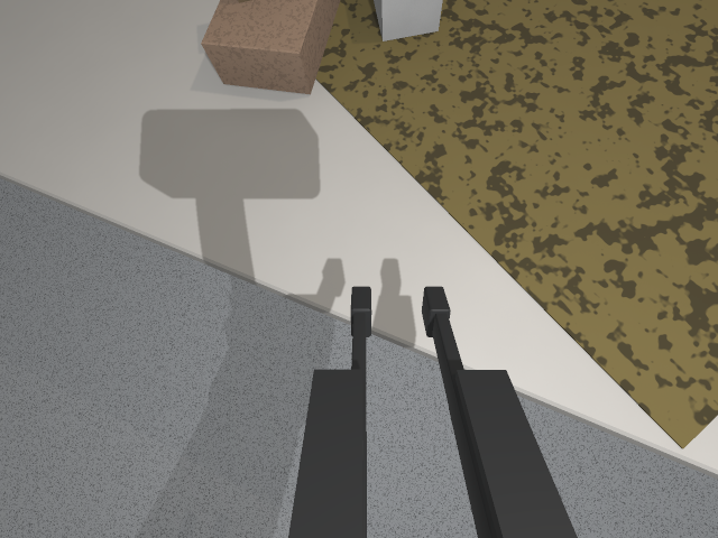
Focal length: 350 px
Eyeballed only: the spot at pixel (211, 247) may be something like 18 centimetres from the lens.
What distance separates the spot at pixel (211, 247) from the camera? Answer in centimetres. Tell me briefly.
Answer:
It's 24.3 centimetres away.
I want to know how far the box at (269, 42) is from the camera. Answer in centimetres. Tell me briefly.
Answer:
About 24.2 centimetres.
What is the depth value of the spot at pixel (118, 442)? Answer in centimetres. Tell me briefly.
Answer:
The camera is 86.6 centimetres from the spot at pixel (118, 442).
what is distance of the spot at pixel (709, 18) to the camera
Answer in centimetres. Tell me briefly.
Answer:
Looks like 26.4 centimetres.
